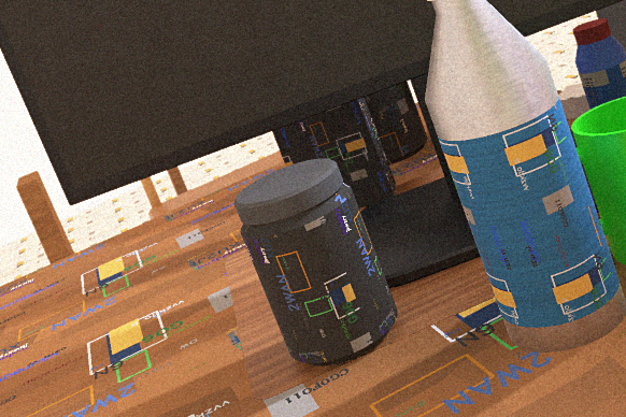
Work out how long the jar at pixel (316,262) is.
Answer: 12.1 cm
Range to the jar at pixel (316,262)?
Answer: 53 cm
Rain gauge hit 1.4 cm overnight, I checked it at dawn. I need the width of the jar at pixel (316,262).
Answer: 7.1 cm
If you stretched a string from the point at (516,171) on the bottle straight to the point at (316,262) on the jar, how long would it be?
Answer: 14.1 cm
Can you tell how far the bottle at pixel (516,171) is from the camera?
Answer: 45.4 cm
